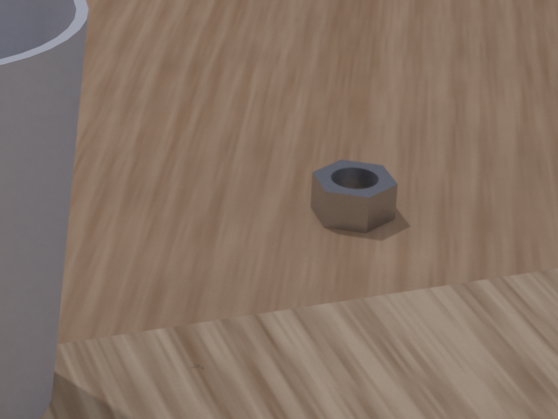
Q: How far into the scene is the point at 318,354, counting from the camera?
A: 474 millimeters.
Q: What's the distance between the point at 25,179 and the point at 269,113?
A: 245 millimeters.
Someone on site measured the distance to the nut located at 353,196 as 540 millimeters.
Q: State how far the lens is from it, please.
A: 540 millimeters.
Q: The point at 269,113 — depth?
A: 630 millimeters.
